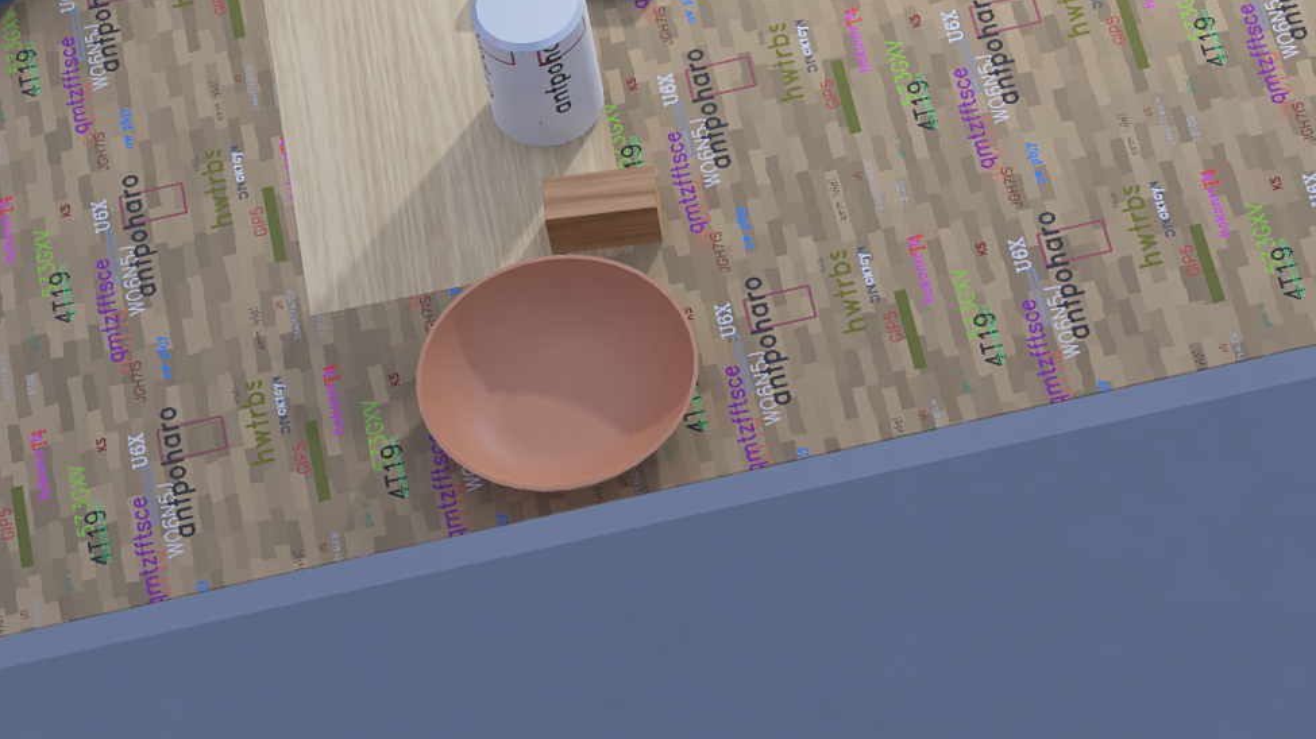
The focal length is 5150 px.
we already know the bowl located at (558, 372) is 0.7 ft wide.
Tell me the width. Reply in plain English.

No need to estimate: it's 0.7 ft.

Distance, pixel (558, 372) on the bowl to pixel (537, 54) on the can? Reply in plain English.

0.8 ft

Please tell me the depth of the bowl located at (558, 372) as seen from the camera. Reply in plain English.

The depth is 13 ft.

